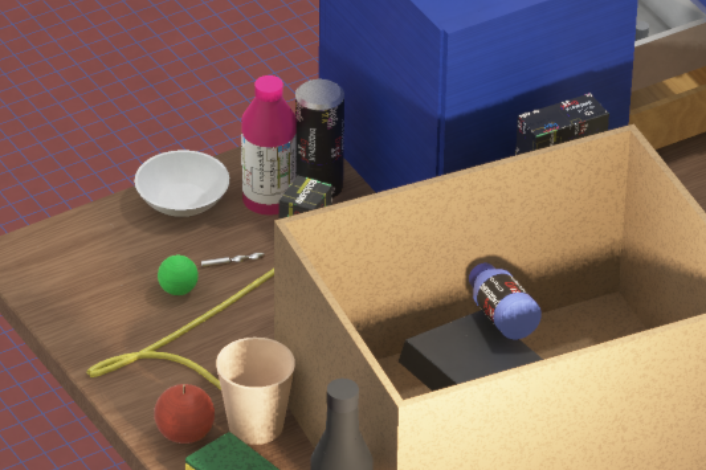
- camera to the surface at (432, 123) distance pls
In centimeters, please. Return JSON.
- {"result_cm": 396}
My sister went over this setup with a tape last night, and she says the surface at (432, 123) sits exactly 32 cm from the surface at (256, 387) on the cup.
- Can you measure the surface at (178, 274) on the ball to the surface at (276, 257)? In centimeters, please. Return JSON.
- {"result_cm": 21}
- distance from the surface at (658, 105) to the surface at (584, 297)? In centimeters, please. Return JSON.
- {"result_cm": 25}
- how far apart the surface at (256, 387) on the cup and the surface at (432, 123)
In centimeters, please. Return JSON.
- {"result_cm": 32}
